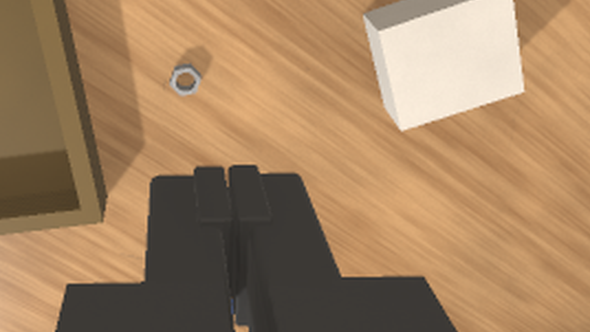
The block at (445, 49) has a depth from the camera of 22.3 centimeters.
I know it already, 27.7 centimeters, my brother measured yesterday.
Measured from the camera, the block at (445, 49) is 27.7 centimeters away.
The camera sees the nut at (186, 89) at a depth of 28.8 centimeters.
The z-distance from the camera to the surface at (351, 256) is 35.1 centimeters.
